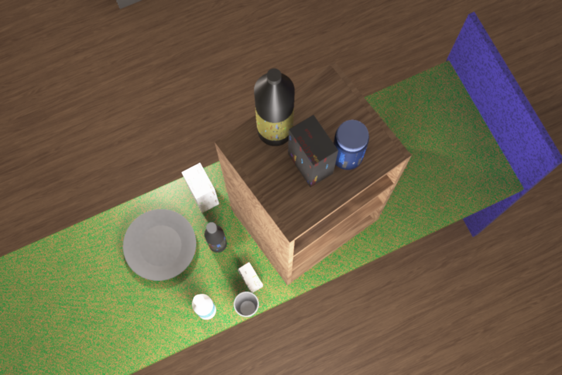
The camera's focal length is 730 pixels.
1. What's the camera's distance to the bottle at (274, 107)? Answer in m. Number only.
1.56
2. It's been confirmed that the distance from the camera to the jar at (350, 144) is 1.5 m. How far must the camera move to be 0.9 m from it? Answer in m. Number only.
0.6
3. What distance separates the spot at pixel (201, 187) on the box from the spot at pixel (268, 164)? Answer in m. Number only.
0.48
